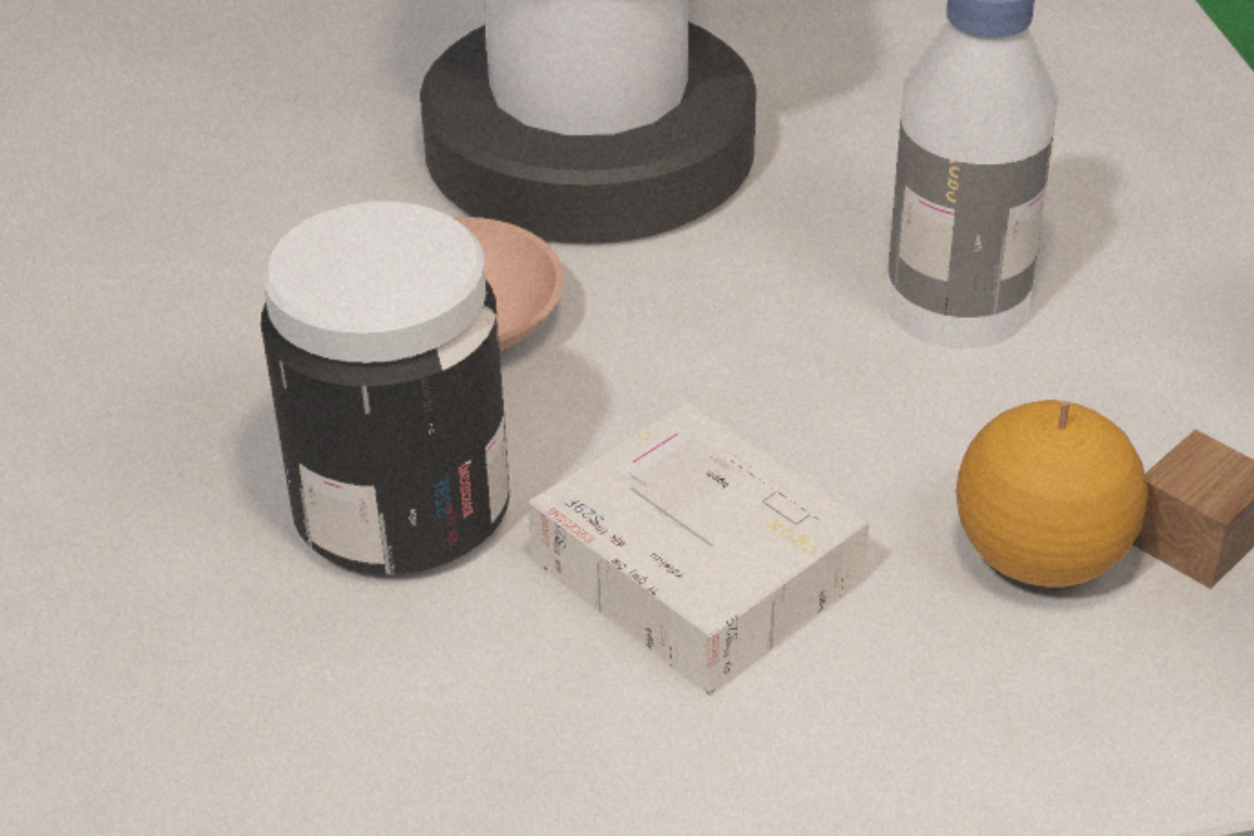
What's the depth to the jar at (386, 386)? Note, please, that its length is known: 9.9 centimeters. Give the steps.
Real size = 9.9 cm (from the question)
Edge pixels: (368, 204), (402, 571)
Size in the image = √((402 - 368)² + (571 - 204)²) = 369 px
Focal length ≈ 2040 px
Depth = focal length · real size / size in the image = 2040 · 9.9 / 369 = 54.7 cm
